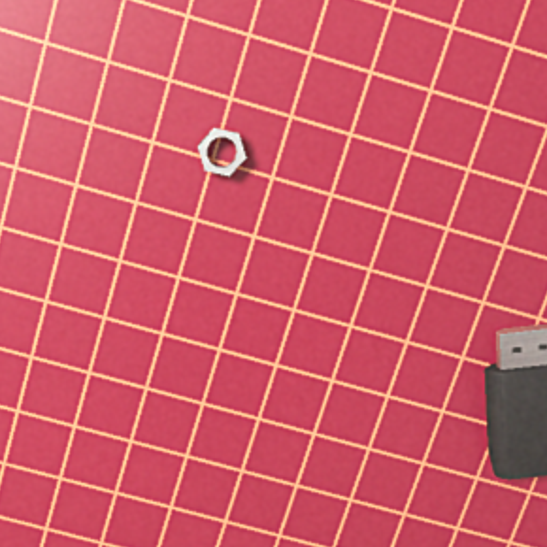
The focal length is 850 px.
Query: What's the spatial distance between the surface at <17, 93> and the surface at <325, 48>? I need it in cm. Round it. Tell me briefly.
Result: Somewhere around 7 cm.
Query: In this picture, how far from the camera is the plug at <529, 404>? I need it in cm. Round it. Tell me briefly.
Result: It's about 21 cm away.
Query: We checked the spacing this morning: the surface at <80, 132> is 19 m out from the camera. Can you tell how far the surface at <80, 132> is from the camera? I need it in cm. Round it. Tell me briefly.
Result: Roughly 19 cm. The 19 m figure must have the wrong number or unit.
